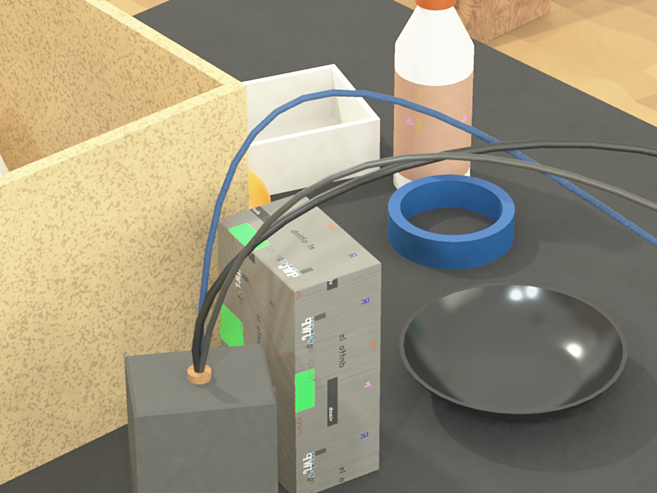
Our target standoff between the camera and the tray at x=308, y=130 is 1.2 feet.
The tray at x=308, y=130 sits 6.9 feet from the camera.
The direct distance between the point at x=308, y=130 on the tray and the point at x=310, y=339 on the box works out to 1.6 feet.
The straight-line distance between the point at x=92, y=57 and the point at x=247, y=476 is 1.3 feet.
